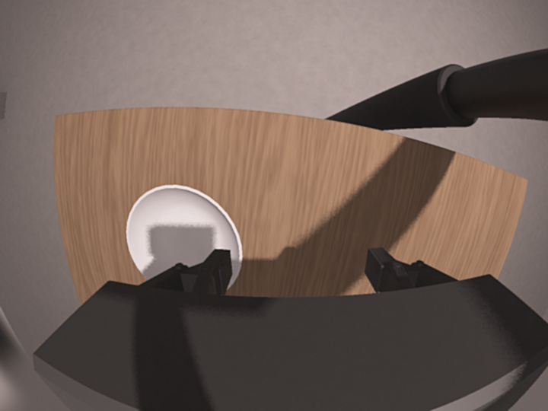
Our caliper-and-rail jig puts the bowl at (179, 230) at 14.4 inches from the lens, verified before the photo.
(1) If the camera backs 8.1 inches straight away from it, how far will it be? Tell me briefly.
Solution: Going by the figure you gave, it's 22.5 inches.
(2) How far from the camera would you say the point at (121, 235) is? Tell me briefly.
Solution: 14.9 inches from the camera.
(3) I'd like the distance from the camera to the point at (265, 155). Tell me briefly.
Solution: Depth: 13.3 inches.
